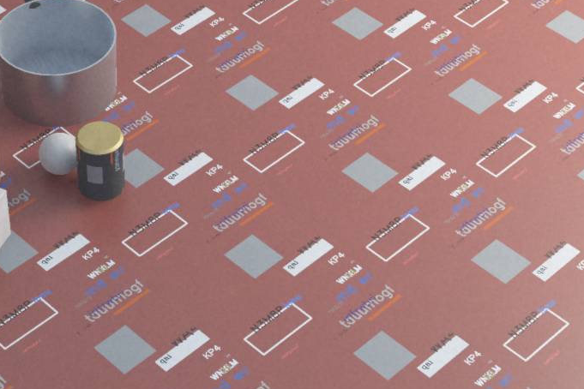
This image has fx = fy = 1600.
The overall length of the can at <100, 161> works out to 0.4 ft.
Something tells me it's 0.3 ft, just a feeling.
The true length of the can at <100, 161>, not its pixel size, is 0.4 ft.
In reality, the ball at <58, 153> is 0.2 ft wide.
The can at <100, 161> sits 8 ft from the camera.
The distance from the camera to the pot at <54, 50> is 9 ft.
